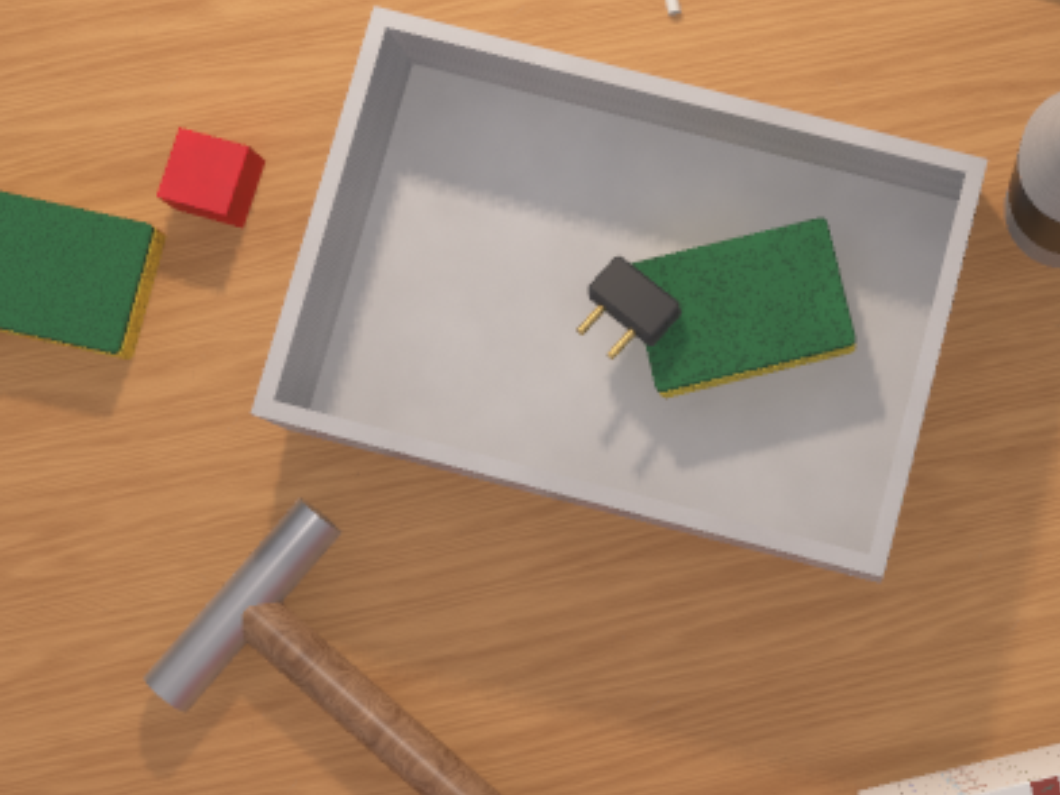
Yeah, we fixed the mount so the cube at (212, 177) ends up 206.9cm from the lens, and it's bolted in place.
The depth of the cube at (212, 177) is 206.9cm.
